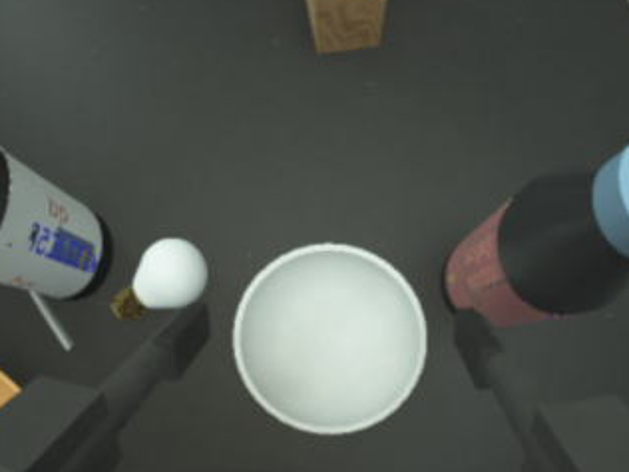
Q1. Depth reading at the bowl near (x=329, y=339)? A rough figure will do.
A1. 22 cm.

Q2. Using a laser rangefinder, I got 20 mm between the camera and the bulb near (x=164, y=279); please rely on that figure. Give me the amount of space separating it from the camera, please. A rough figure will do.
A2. 20 mm can't be right. It looks like about 20 cm.

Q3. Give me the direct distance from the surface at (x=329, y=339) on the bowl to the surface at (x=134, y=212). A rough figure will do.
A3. 14 cm.

